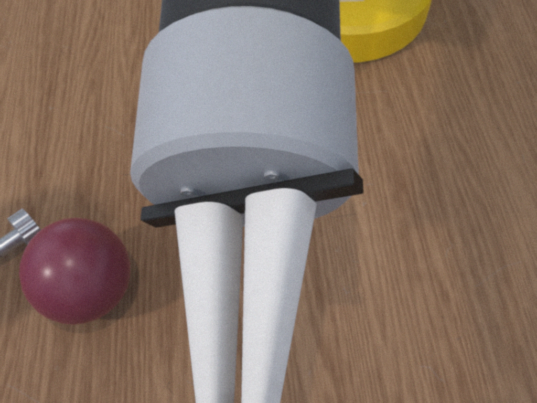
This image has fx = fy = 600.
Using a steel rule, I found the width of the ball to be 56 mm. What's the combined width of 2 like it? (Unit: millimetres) 112 mm
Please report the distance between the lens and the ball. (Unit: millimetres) 305 mm
